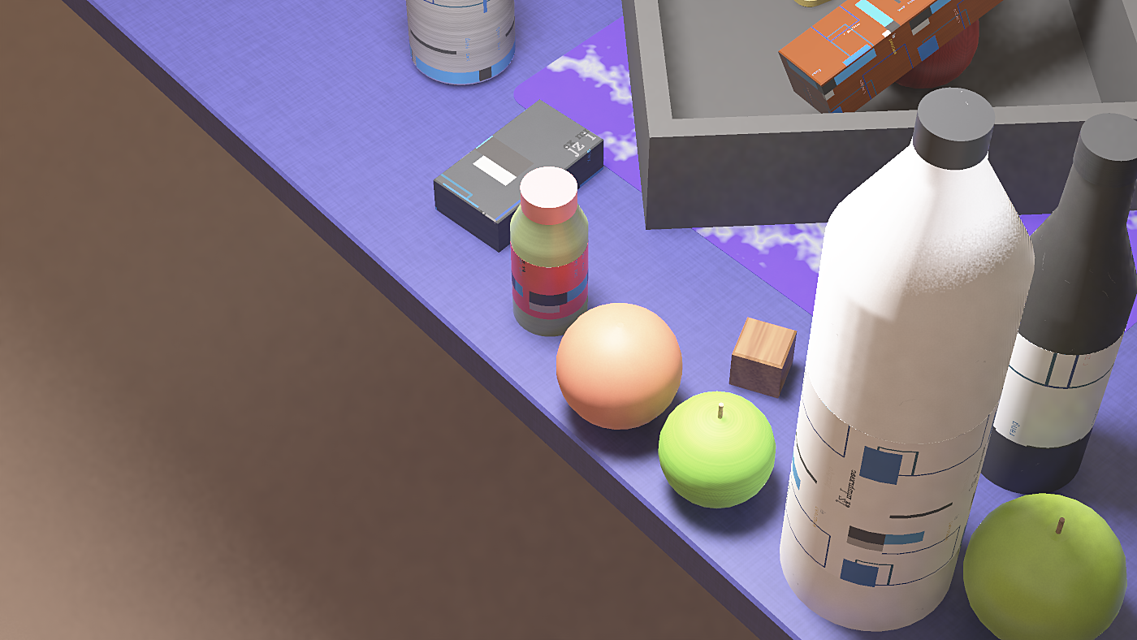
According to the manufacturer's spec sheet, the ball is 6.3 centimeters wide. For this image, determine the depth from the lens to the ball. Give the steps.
True size ≈ 6.3 cm (given)
Edges: (556, 366), (682, 366)
Size in pixels = 682 − 556 = 126 px
Focal length ≈ 2010 px
Depth = focal length × true size ÷ size in pixels = 2010 × 6.3 ÷ 126 = 100.5 cm
